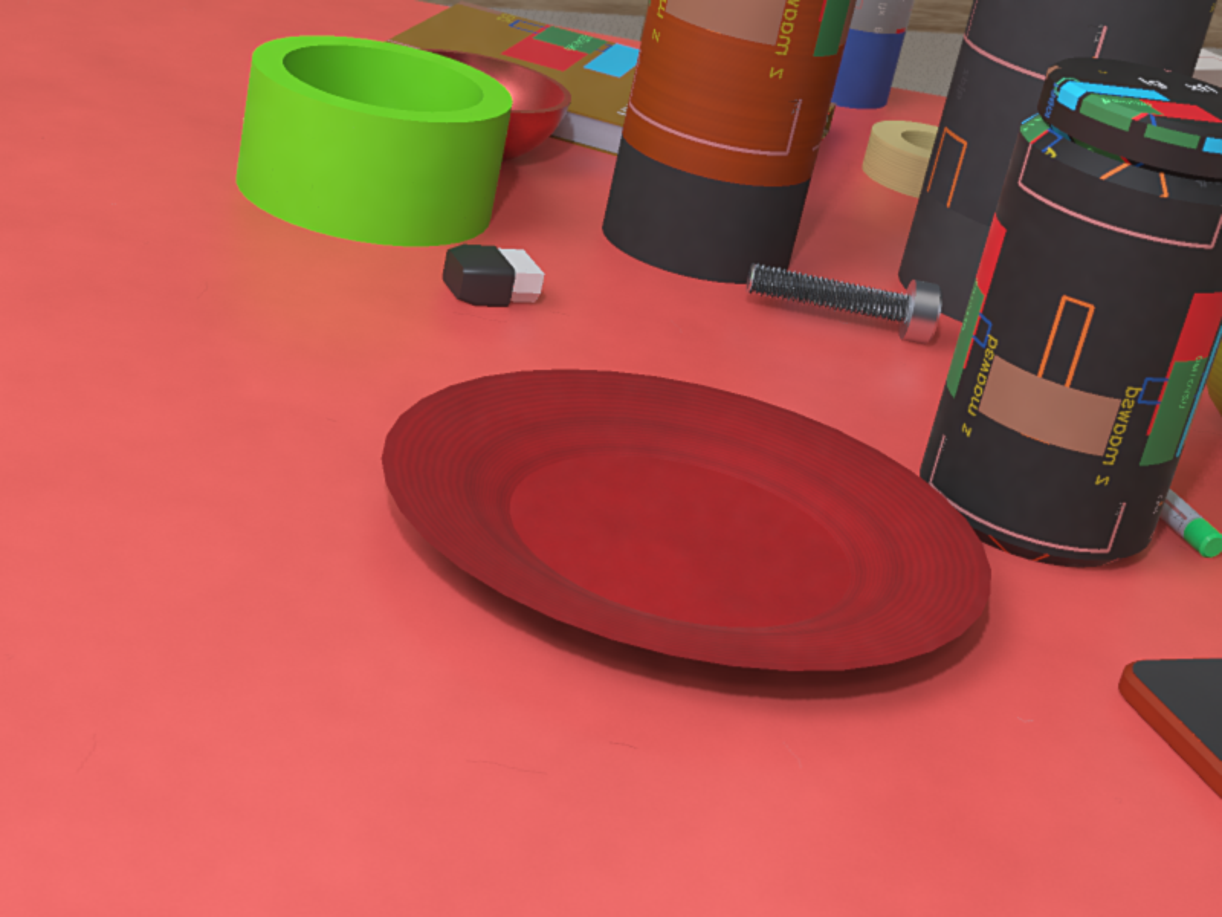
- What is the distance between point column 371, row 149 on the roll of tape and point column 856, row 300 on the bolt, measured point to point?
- about 186 mm
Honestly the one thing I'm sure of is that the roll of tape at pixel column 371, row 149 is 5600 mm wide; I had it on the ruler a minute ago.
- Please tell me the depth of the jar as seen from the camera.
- about 618 mm
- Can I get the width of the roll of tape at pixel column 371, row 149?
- That 5600 mm doesn't fit this picture. I'd estimate 95 mm.
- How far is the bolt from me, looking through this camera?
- about 798 mm
